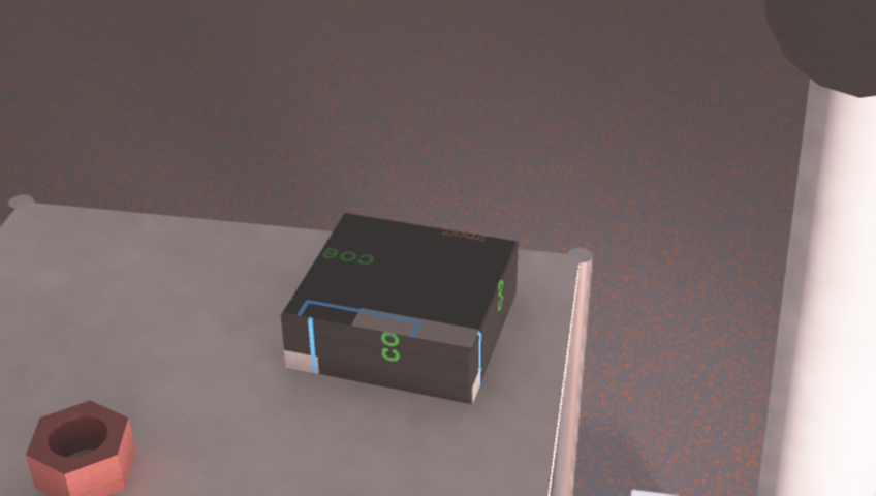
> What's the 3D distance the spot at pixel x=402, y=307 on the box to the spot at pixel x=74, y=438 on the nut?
0.13 m
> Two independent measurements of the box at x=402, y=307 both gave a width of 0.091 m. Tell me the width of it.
0.091 m
